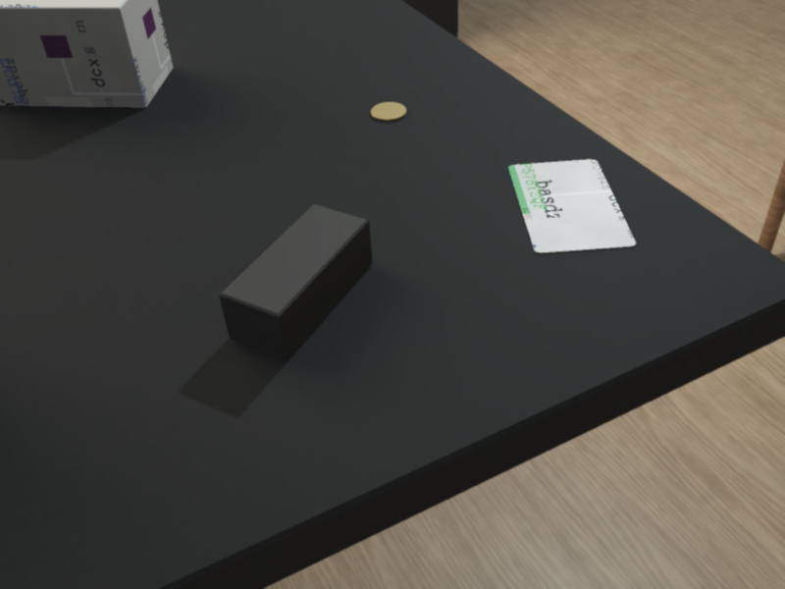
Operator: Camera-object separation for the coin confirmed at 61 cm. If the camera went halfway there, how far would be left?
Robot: 30.5 cm.
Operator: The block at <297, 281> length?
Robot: 9.4 cm.
